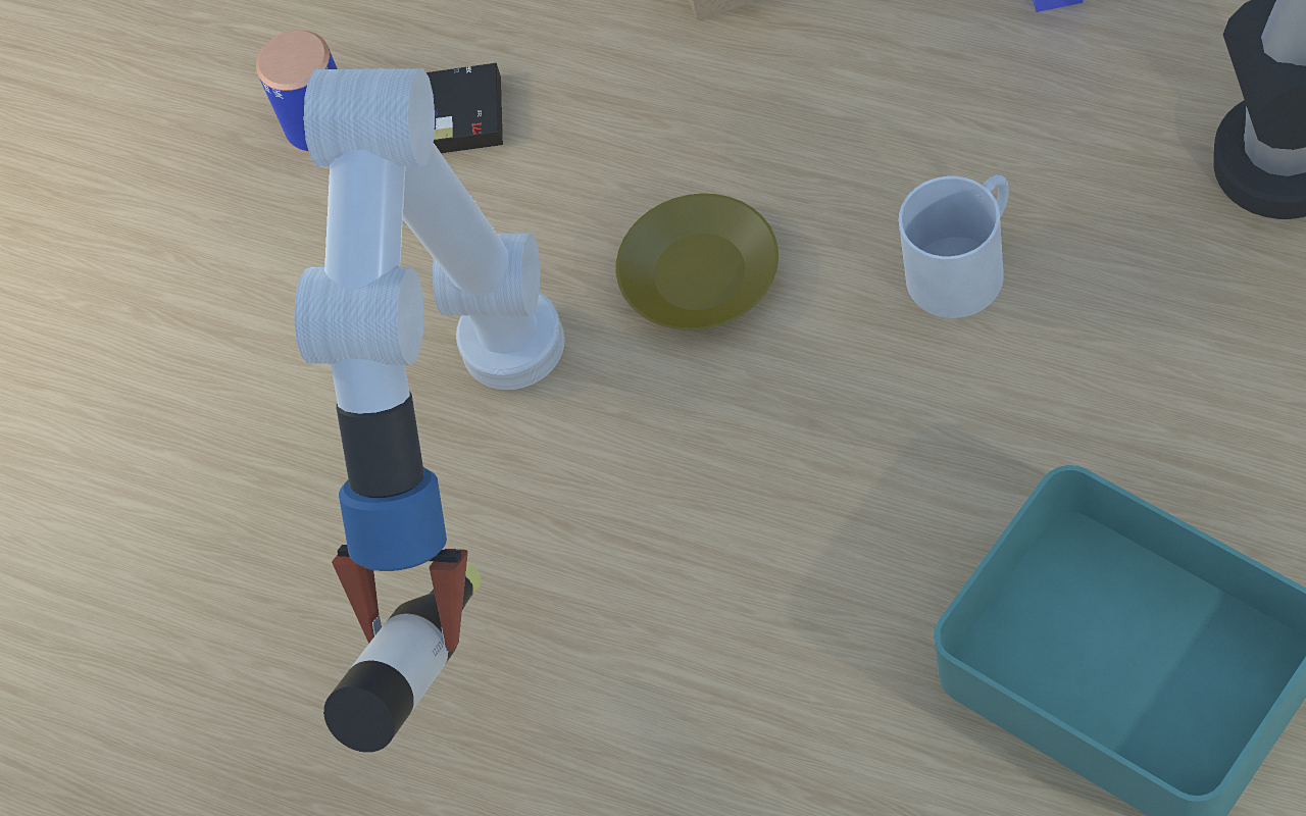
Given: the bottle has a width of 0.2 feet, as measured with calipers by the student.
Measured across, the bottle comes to 0.2 feet.
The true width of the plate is 0.5 feet.
